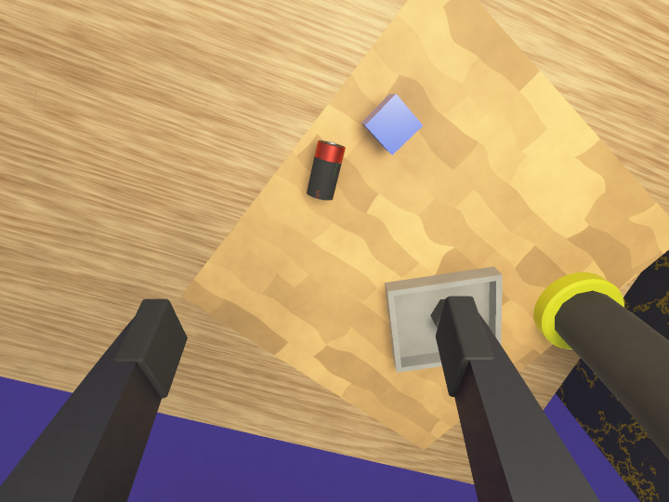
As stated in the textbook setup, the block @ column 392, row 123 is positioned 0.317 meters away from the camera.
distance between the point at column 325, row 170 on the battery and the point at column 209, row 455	1.724 meters
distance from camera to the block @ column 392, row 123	0.317 meters
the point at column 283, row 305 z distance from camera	0.42 meters
